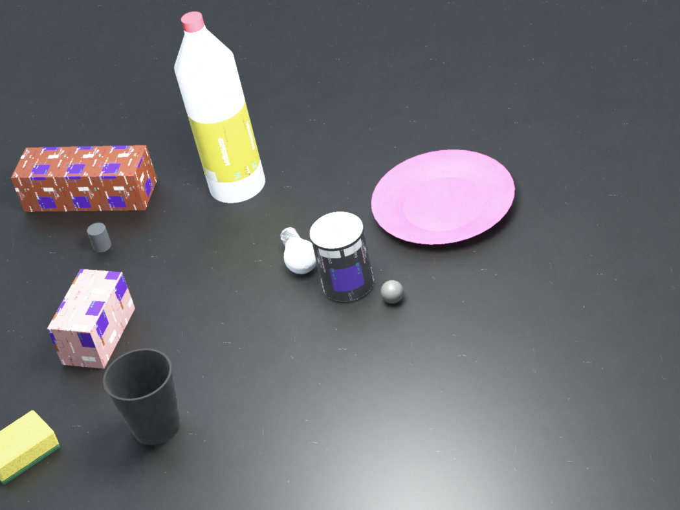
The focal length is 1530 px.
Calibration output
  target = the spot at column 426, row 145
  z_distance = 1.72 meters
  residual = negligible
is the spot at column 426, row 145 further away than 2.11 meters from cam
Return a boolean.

false

